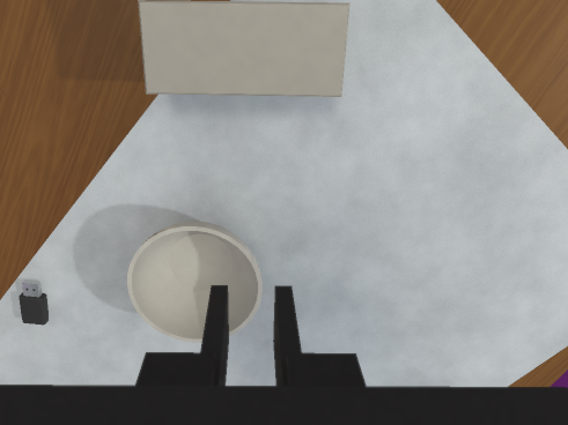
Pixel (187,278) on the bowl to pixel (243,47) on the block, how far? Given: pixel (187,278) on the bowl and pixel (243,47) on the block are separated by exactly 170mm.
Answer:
170mm
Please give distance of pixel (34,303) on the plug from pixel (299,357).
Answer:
295mm
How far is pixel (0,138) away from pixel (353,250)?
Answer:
247mm
